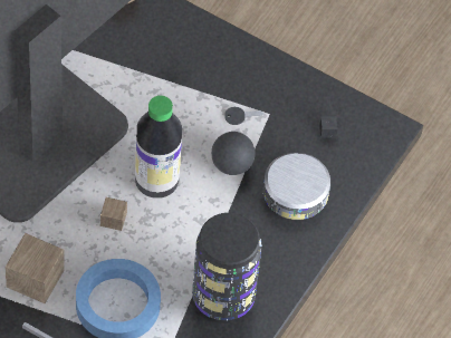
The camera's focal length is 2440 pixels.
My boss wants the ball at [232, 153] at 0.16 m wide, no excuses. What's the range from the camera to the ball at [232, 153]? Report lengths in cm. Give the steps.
Actual size: about 5.6 cm
Opposite edges: (211, 153), (255, 153)
Size in the image = 255 - 211 = 44 px
Depth = focal length * actual size / size in the image = 2440 * 5.6 / 44 = 310.5 cm
